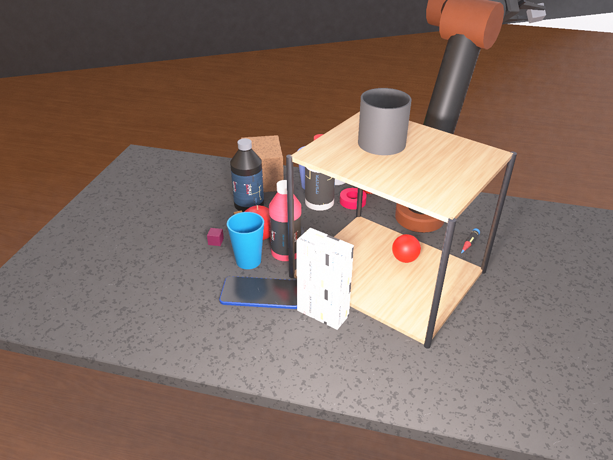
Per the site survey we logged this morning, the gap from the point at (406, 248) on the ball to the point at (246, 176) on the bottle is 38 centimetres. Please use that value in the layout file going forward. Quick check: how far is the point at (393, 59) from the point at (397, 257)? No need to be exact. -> Approximately 356 centimetres.
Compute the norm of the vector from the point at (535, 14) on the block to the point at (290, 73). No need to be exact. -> Approximately 292 centimetres.
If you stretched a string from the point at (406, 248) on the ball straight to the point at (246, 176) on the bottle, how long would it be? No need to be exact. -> 38 centimetres.
